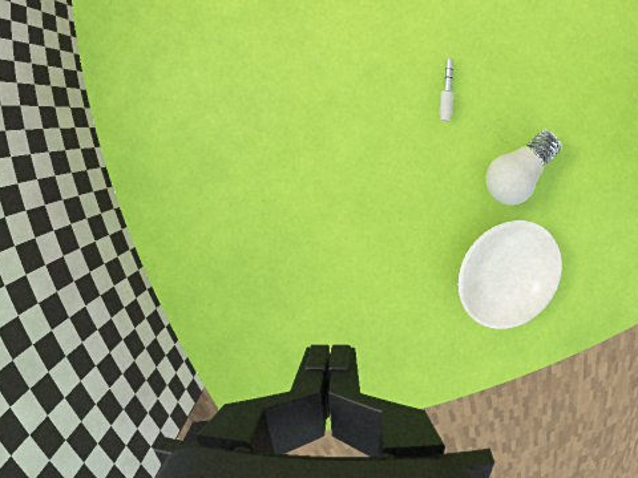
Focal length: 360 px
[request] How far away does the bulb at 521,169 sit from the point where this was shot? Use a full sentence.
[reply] The bulb at 521,169 sits 24.5 cm from the camera.
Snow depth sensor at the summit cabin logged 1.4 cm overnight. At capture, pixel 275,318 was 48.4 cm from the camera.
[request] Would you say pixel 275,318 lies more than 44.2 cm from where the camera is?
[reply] yes
